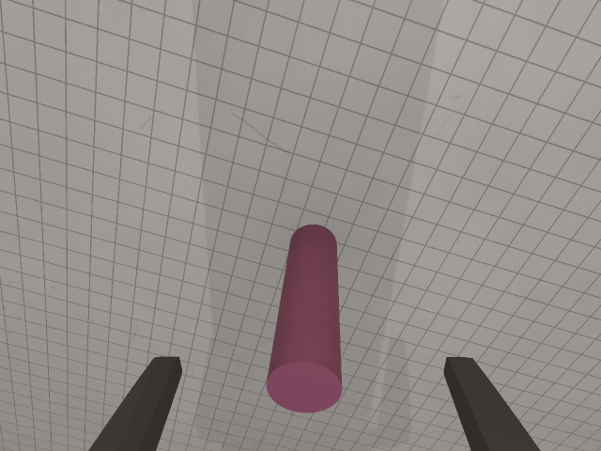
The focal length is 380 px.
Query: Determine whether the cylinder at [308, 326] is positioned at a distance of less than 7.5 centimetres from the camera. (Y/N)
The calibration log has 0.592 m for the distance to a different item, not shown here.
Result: N
